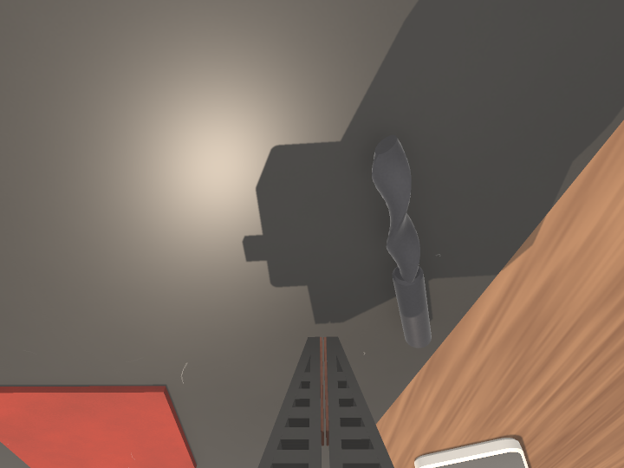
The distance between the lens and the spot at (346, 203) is 11 cm.
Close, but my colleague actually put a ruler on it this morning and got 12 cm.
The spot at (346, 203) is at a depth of 12 cm.
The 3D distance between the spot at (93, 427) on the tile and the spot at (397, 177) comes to 23 cm.
